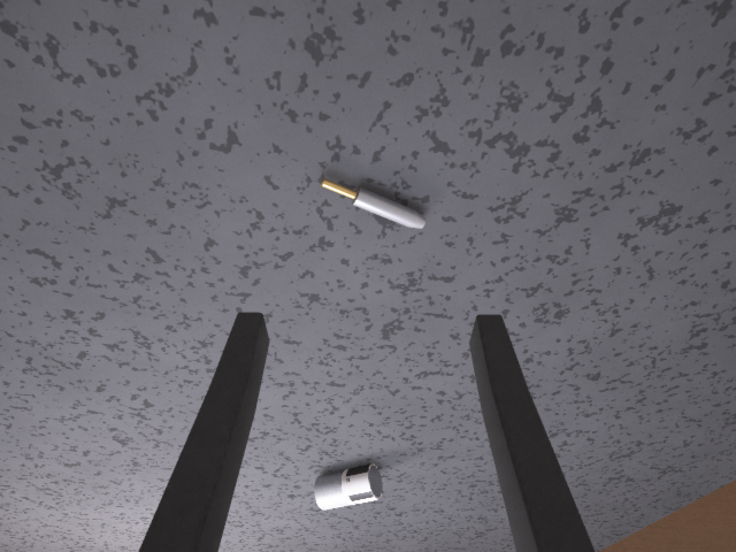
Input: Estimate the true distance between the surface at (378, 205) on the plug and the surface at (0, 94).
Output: Around 168mm
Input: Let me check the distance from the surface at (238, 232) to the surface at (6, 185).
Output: Around 111mm
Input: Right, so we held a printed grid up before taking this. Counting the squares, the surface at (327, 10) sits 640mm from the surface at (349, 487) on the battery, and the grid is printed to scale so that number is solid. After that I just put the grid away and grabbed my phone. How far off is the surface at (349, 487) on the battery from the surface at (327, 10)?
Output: 640mm
